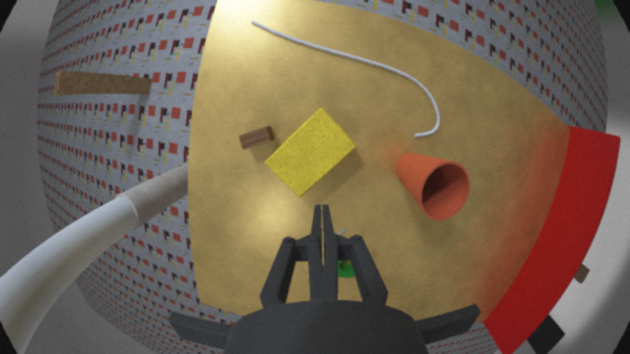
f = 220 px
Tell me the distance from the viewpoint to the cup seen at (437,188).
27 cm

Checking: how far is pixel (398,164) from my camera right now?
31 cm

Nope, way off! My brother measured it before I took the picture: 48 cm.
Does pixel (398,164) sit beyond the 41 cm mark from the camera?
Yes

